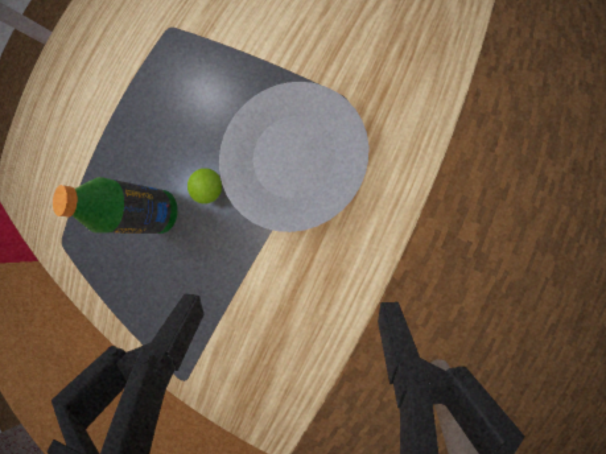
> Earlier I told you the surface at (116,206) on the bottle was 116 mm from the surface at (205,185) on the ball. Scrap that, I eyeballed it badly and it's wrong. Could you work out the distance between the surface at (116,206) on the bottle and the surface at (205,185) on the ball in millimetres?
103
